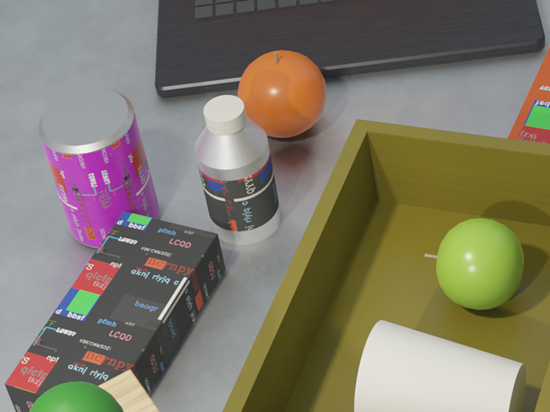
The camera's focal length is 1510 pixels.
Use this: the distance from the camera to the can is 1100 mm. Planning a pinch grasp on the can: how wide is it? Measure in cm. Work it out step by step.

Depth = 110.0 cm (your figure)
Edge pixels: (54, 180), (144, 151)
Span in the image = √((144 - 54)² + (180 - 151)²) = 95 px
Actual span = depth · span in the image / focal length = 110.0 · 95 / 1510 = 6.9 cm
